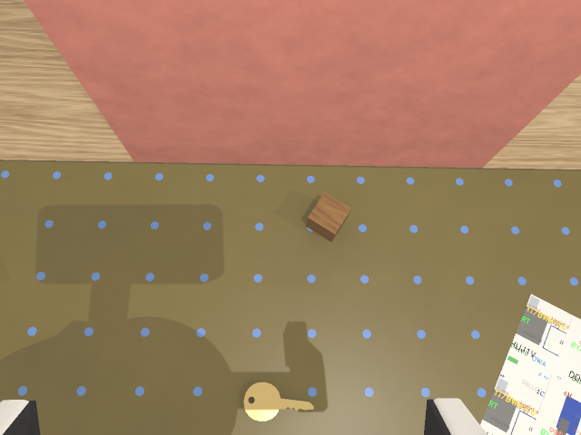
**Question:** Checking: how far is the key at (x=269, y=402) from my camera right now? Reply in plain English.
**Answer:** Its depth is about 11.6 in.

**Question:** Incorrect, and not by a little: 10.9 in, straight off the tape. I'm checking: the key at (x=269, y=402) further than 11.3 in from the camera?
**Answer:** no

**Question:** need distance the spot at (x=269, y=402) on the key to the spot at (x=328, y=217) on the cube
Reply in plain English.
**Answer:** 4.5 in

